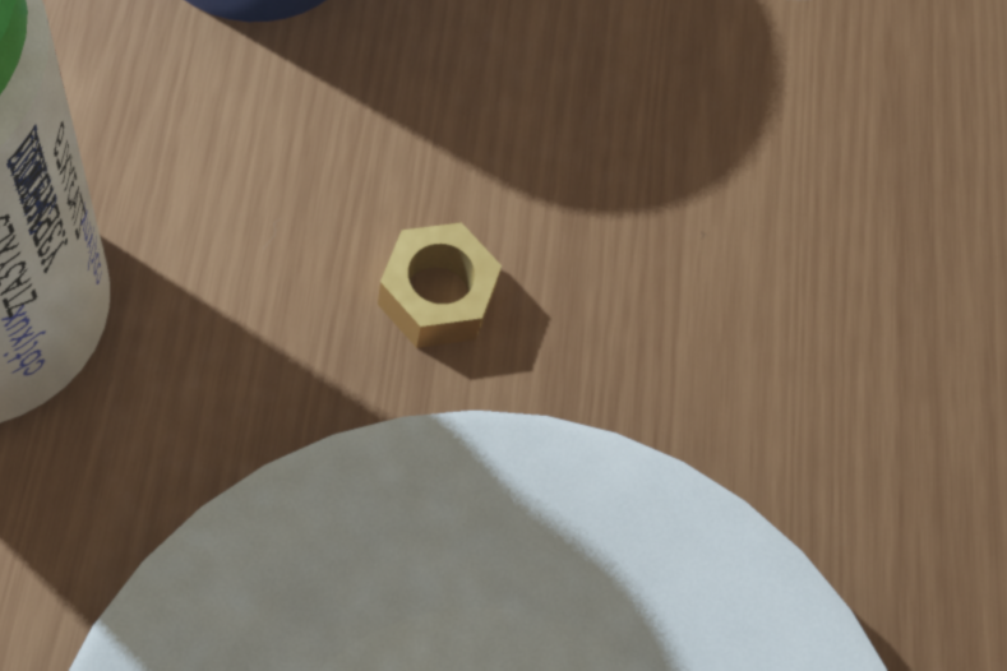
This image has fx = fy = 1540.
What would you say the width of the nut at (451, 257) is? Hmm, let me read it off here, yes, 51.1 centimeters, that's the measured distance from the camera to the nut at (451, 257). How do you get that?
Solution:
Distance: about 51.1 cm (from the question)
Endpoints: (387, 266), (488, 304)
Span in pixels = sqrt((488 - 387)^2 + (304 - 266)^2) = 108 px
True span = distance * span in pixels / focal length = 51.1 * 108 / 1540 = 3.6 cm
